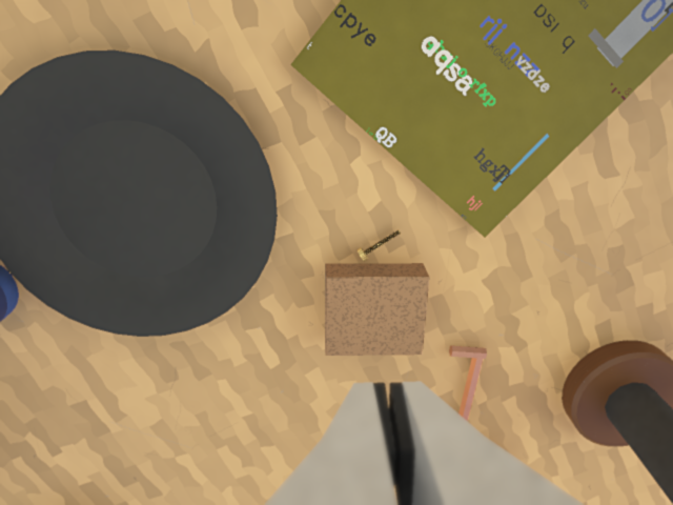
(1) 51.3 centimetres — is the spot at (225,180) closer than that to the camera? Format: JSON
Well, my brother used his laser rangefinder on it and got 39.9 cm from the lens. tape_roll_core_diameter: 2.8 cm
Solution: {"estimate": true}
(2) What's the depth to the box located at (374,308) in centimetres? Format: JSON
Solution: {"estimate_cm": 42.5}
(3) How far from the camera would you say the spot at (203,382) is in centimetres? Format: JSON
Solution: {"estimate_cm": 48}
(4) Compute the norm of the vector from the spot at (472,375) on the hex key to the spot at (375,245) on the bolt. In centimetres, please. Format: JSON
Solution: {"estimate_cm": 15.9}
